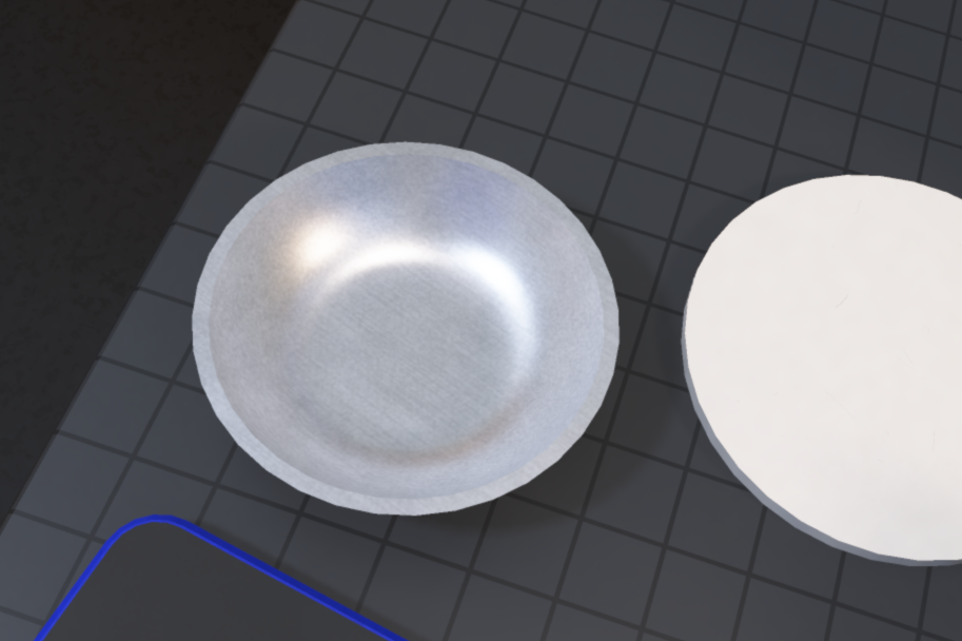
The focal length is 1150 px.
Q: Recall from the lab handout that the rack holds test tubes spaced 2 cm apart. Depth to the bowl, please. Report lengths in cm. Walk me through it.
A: Actual span ≈ 8.0 cm
Opposite edges: (193, 335), (618, 322)
Span in pixels = sqrt((618 - 193)^2 + (335 - 322)^2) = 425 px
Depth = focal length * actual span / span in pixels = 1150 * 8.0 / 425 = 21.6 cm
